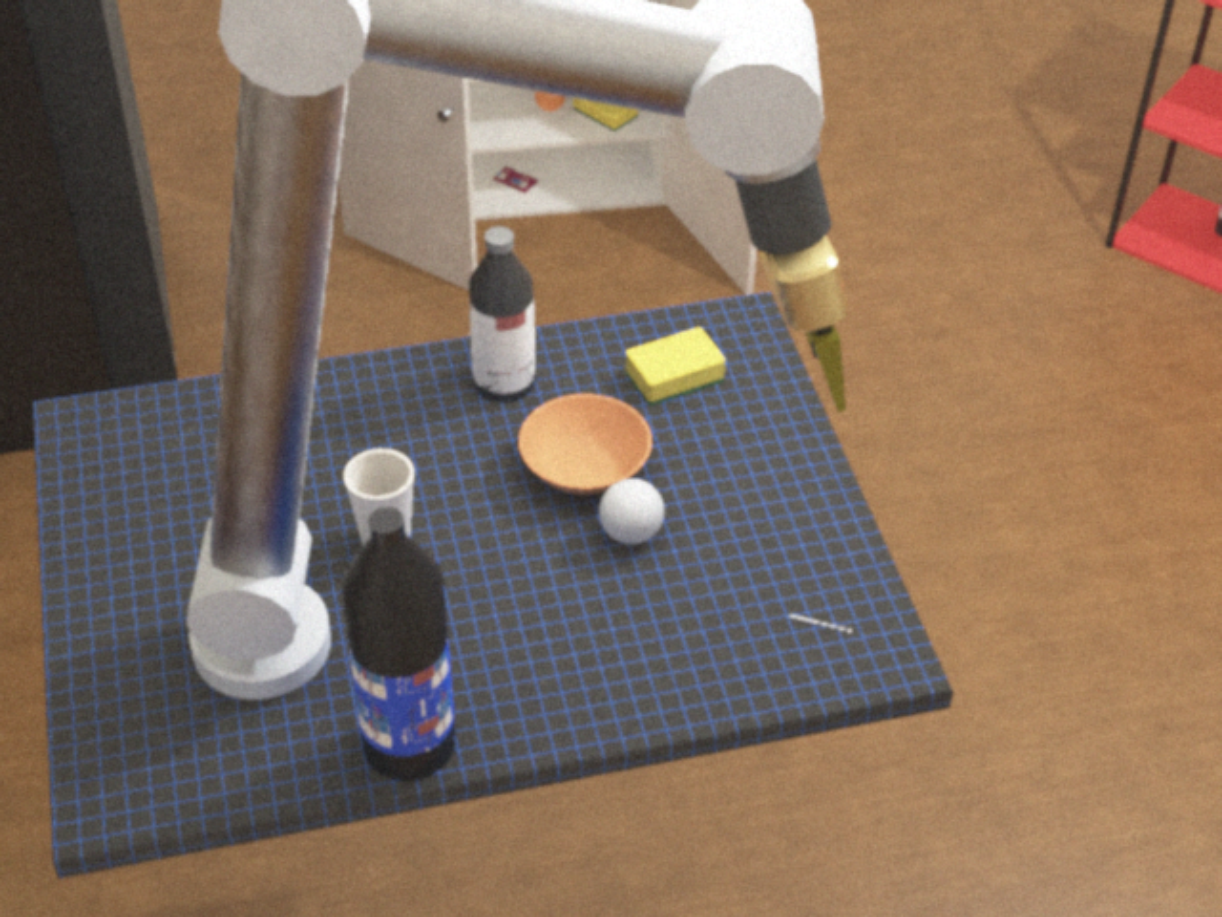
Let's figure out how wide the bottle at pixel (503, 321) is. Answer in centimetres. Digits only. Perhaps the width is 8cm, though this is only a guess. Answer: 7
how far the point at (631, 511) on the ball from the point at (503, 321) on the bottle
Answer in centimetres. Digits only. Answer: 27
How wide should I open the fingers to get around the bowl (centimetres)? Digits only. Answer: 14
